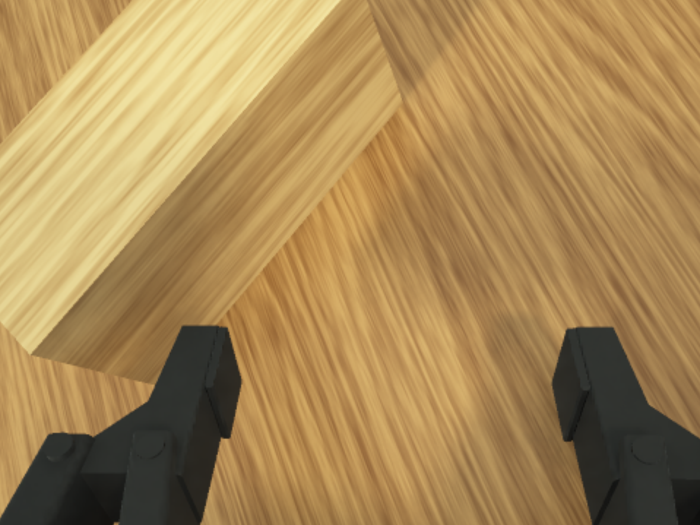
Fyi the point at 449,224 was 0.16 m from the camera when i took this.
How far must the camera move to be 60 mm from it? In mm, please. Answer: 100
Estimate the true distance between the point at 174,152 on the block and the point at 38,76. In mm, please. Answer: 110
